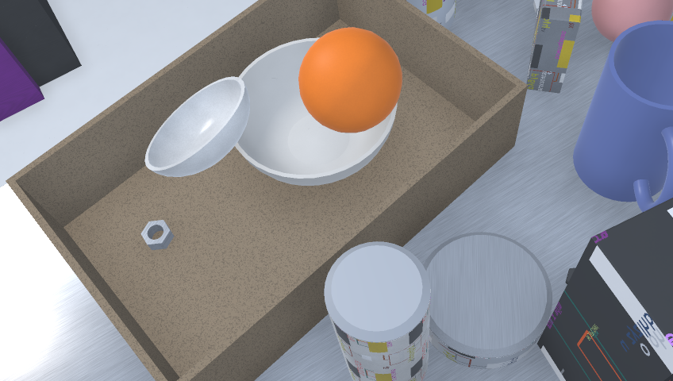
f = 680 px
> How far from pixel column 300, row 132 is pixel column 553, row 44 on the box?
That's roughly 201 millimeters.
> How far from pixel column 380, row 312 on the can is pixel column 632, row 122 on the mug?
207 millimeters
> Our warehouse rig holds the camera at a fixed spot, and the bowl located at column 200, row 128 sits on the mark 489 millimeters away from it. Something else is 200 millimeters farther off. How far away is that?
It works out to 689 millimeters.
